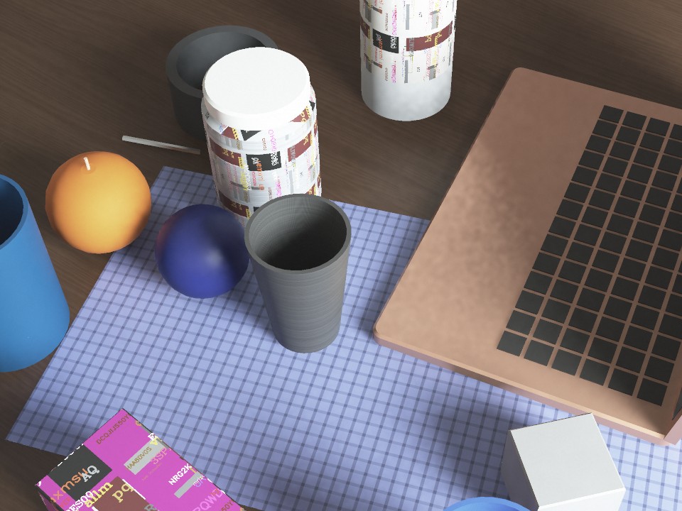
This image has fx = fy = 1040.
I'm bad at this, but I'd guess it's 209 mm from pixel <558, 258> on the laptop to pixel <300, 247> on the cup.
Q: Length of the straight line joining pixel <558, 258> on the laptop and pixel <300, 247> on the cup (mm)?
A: approx. 187 mm
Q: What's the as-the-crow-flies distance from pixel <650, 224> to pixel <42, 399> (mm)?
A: approx. 449 mm
